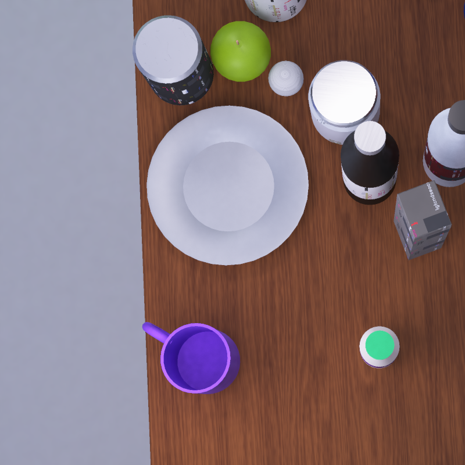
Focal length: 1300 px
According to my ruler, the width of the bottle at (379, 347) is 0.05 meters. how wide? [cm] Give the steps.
Real size = 5.0 cm, as given
No estimate is needed, so the answer is 5.0 cm.
